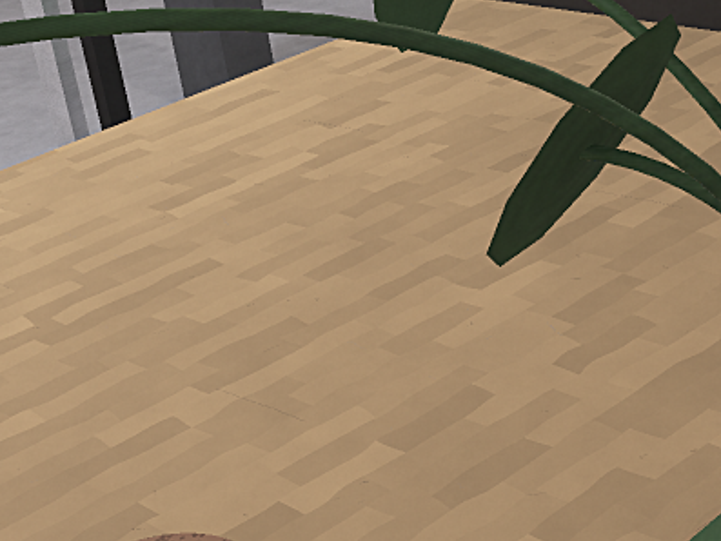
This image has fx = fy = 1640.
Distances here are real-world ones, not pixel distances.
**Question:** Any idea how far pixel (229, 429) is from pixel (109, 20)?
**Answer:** It comes to 50 centimetres.

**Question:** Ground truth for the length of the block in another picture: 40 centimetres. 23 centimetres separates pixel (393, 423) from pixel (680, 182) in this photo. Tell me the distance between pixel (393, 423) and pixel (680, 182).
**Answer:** It comes to 23 centimetres.

